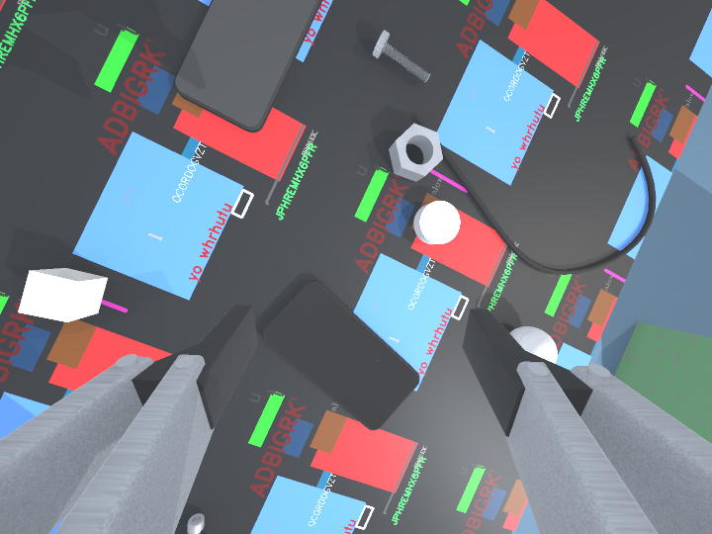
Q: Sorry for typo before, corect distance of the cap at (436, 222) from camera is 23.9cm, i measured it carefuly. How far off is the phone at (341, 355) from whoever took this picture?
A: 23.8cm
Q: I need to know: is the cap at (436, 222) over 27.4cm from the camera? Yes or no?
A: no
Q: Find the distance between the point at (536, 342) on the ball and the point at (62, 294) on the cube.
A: 34.8cm
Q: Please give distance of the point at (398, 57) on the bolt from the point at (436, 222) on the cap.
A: 13.7cm
